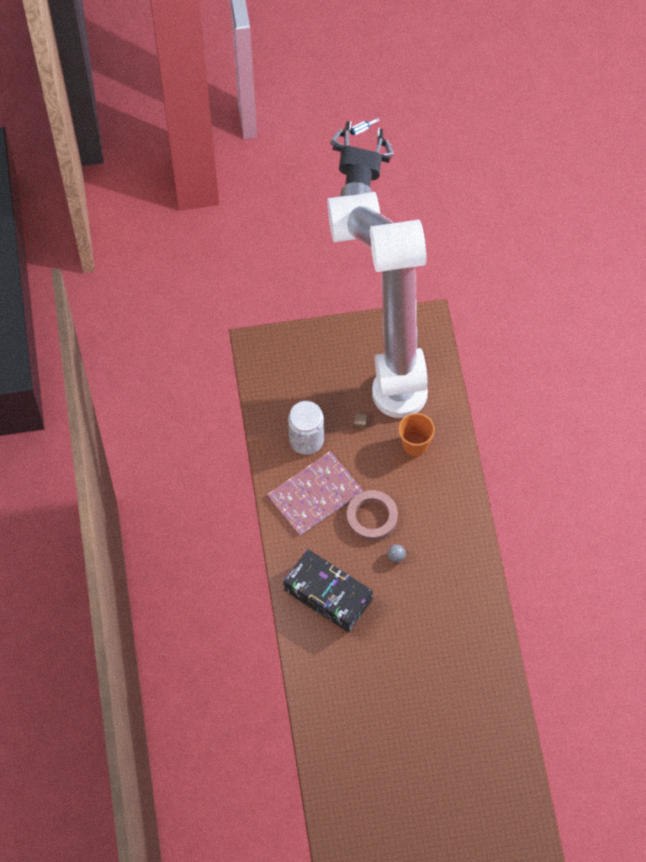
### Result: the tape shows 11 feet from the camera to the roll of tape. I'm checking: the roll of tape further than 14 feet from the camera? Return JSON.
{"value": false}

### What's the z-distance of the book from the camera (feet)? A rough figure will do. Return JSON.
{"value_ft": 11}

